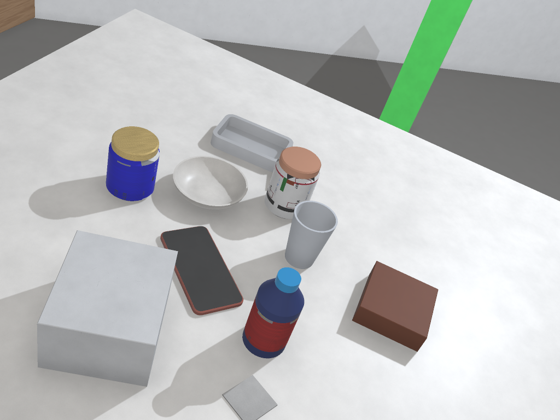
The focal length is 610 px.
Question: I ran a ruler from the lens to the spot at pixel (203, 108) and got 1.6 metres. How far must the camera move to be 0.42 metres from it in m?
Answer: 1.18

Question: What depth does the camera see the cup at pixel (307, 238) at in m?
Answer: 1.191

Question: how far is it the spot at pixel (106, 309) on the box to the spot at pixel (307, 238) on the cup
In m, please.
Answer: 0.424

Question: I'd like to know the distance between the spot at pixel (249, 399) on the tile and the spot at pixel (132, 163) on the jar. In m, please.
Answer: 0.513

